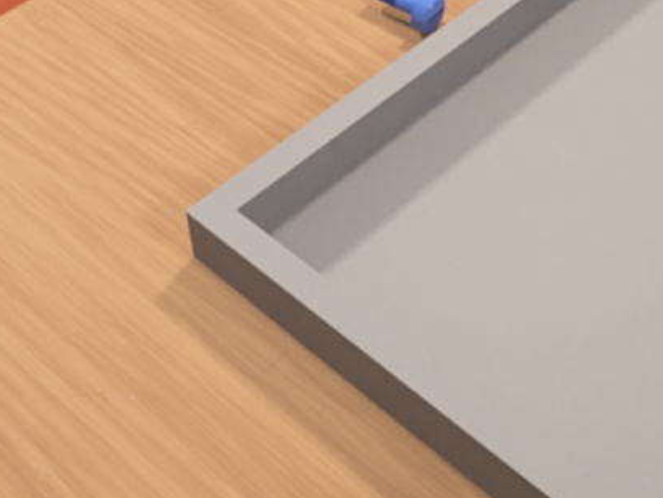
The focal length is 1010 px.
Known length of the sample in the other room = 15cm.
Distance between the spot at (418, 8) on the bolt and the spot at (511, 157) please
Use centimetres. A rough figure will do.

6cm.

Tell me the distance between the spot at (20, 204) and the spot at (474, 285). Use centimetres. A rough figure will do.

11cm.

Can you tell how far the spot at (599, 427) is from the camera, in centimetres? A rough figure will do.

20cm.

